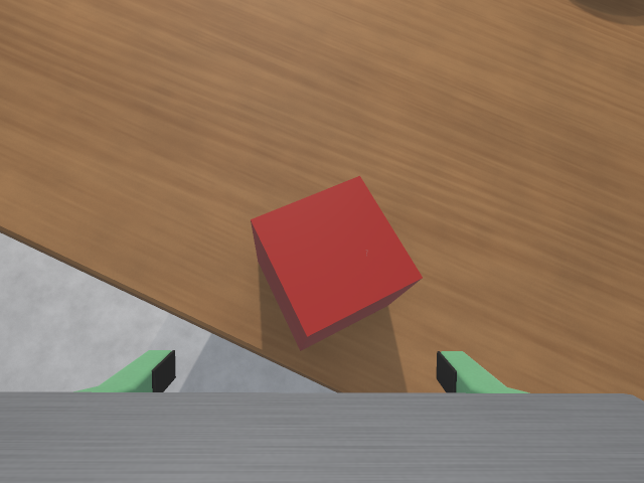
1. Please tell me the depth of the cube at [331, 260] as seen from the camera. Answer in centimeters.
17 cm
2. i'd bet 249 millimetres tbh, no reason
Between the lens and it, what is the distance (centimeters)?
17 cm
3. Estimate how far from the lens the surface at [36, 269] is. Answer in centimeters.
101.5 cm
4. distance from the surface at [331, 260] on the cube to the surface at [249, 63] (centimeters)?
20 cm
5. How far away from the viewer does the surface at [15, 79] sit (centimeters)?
26.1 cm
